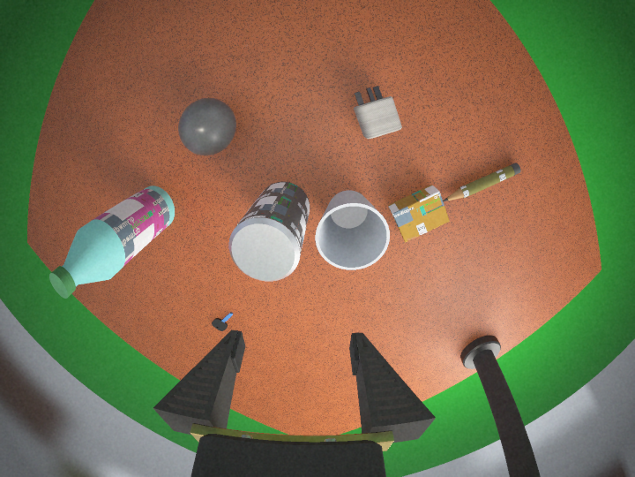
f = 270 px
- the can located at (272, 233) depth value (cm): 22.4
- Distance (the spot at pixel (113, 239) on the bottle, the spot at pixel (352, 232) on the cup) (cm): 28.3
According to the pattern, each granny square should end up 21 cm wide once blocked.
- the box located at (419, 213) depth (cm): 30.6
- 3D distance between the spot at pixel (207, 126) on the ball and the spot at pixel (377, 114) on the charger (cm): 17.1
